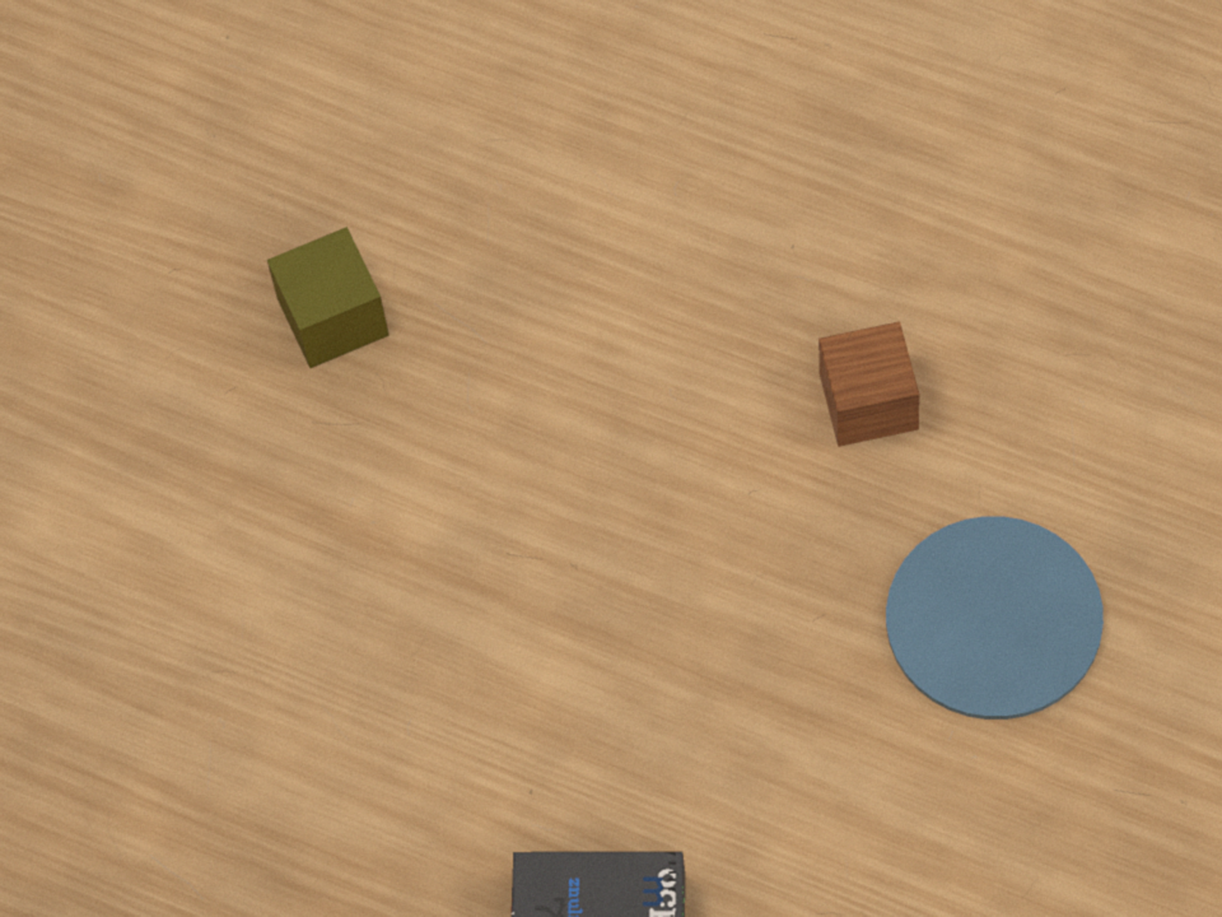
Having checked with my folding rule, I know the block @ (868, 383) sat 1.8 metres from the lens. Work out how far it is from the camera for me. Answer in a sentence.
The range from the camera to the block @ (868, 383) is 1.8 metres.

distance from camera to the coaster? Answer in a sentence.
The coaster has a depth from the camera of 1.79 metres.

